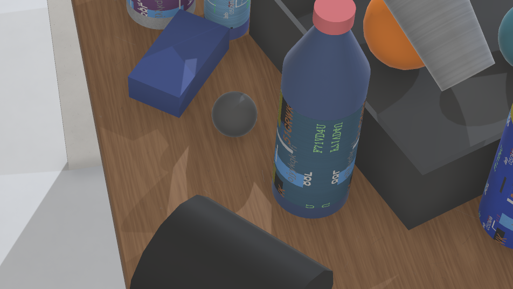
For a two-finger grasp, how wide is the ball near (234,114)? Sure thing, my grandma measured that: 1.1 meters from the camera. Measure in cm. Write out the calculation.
Depth ≈ 110.0 cm (given)
Edges: (212, 114), (257, 114)
Size in the image = 257 - 212 = 45 px
Focal length ≈ 1230 px
Real size = depth * size in the image / focal length = 110.0 * 45 / 1230 = 4.0 cm
